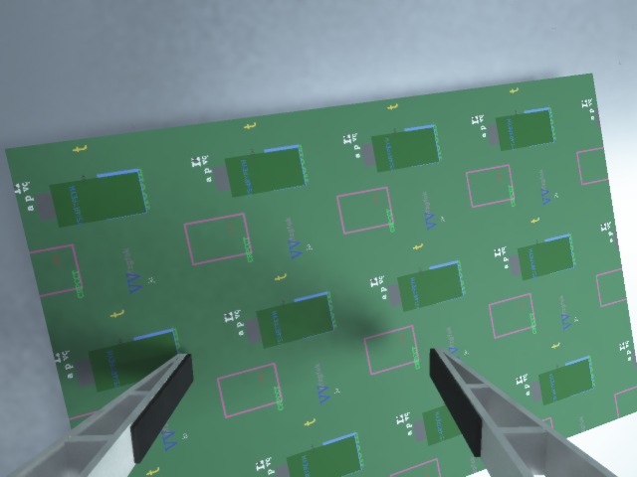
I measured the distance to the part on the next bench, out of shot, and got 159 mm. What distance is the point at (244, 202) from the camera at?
132 mm from the camera.
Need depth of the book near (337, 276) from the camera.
140 mm or so.
